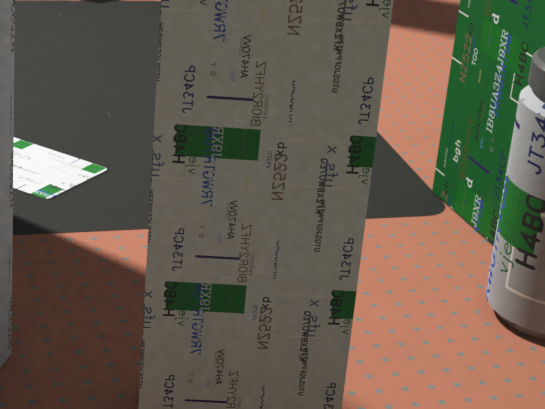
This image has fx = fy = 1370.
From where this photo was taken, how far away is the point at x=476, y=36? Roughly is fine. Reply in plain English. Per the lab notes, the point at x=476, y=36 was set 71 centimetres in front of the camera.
Based on your figure, 71 centimetres.
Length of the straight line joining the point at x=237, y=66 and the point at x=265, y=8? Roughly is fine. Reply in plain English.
Straight line: 2 centimetres.
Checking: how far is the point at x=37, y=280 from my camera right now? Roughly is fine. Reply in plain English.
That's 63 centimetres.
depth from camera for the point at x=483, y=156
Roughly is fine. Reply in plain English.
It's 71 centimetres away.
